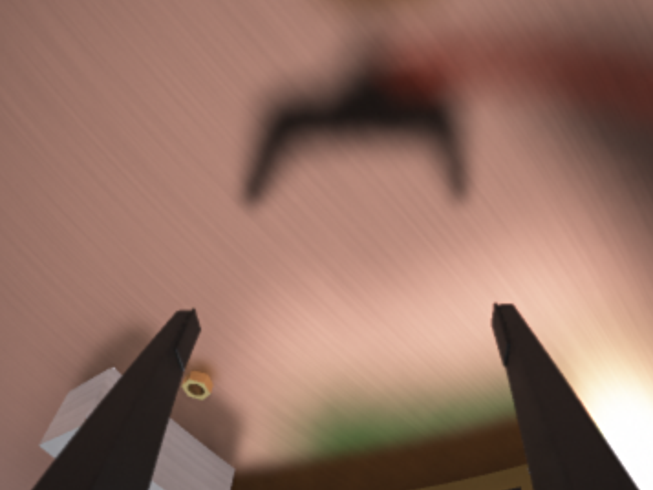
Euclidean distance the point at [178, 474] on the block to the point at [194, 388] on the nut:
0.039 m
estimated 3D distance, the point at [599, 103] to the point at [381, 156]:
0.061 m
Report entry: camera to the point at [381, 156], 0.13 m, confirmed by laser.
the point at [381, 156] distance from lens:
0.13 m
